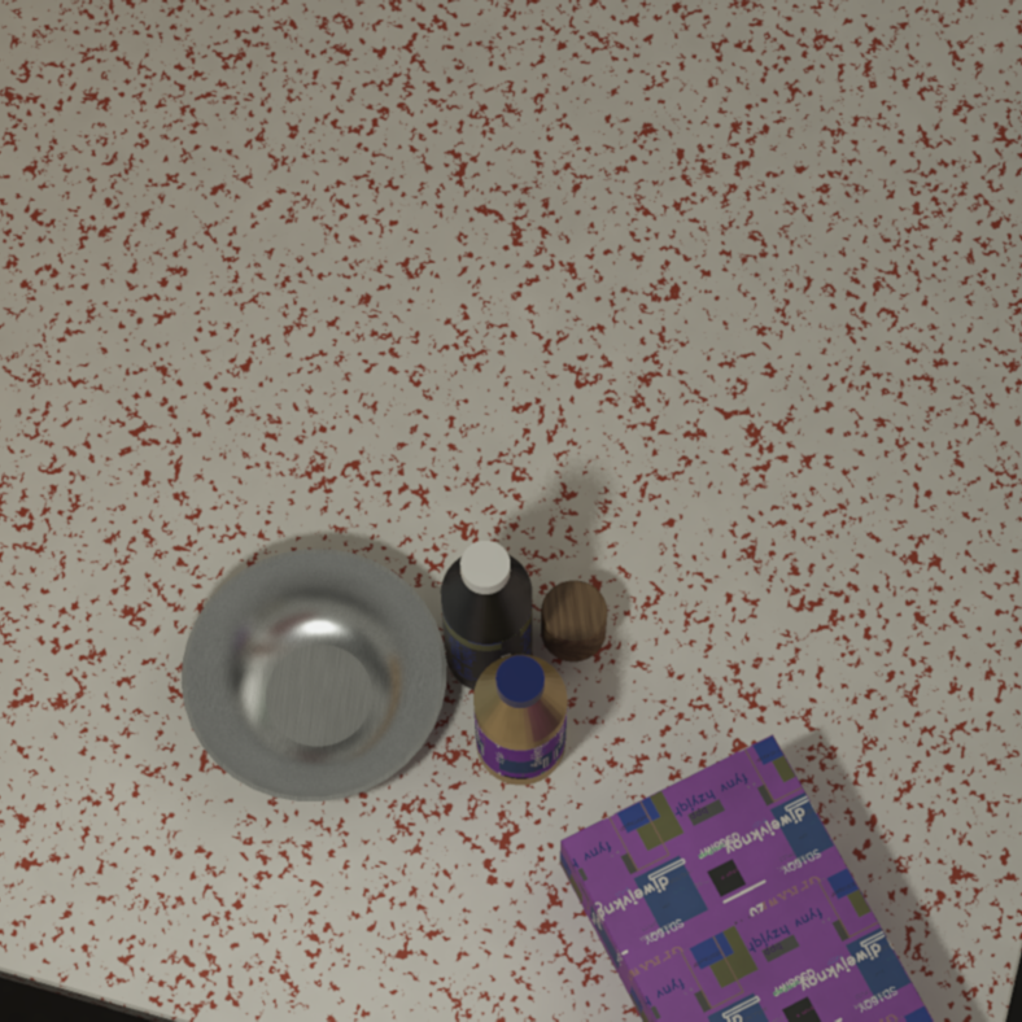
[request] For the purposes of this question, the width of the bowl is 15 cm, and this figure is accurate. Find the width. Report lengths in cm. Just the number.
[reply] 15
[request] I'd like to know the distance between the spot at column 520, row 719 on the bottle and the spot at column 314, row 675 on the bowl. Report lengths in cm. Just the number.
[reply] 16
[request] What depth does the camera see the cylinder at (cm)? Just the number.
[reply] 168
